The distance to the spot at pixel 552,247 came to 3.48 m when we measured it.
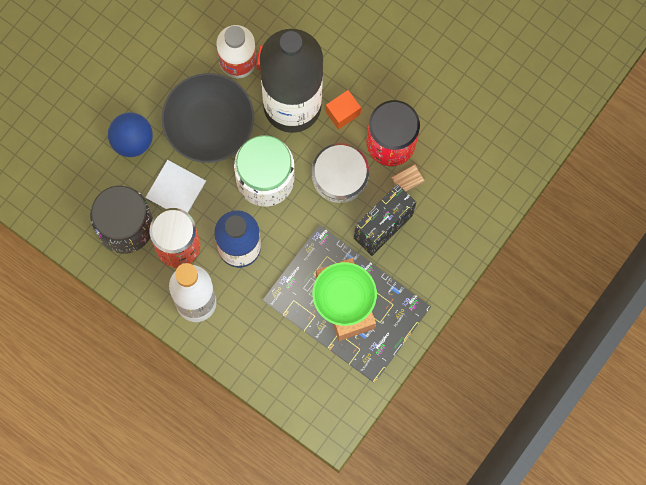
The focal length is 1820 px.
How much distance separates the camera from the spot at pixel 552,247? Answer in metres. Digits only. 3.48
